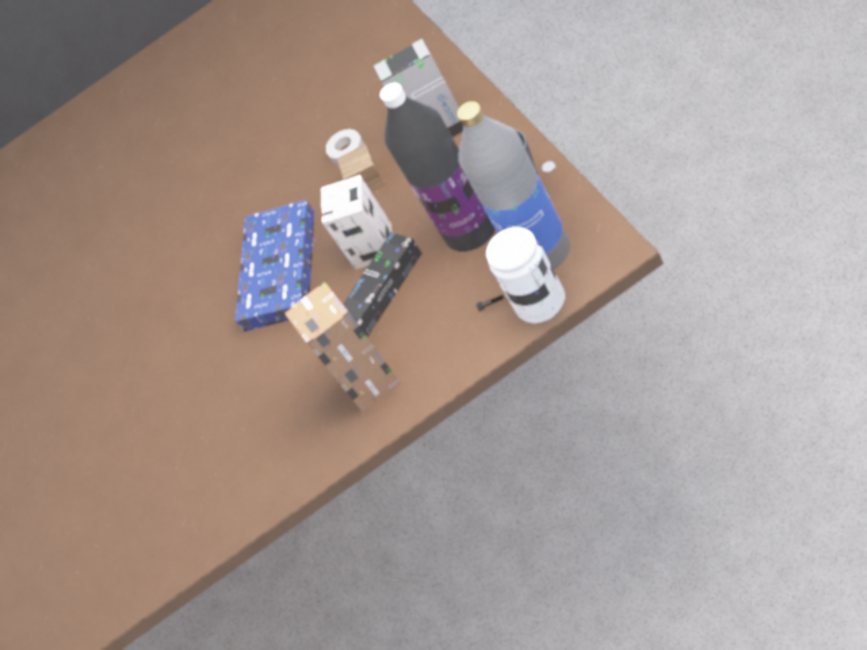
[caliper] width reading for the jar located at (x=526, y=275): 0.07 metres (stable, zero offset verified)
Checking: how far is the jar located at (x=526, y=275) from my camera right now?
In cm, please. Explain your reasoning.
Actual span ~ 7.0 cm, as given
Opposite edges: (502, 287), (549, 262)
Span in the image = sqrt((549 - 502)**2 + (287 - 262)**2) = 53 px
Focal length ~ 1370 px
Depth = focal length * actual span / span in the image = 1370 * 7.0 / 53 = 180.9 cm
